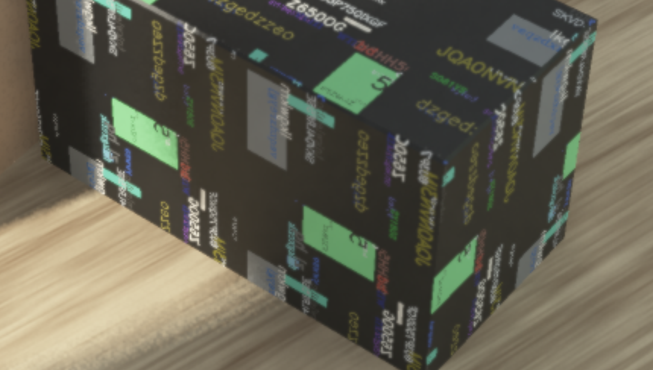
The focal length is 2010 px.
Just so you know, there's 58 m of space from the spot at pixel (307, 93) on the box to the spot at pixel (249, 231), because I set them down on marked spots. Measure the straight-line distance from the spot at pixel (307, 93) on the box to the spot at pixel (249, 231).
About 58 millimetres, going by the photo. Is 58 m a typo?
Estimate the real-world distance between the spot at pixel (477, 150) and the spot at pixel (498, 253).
49 millimetres.
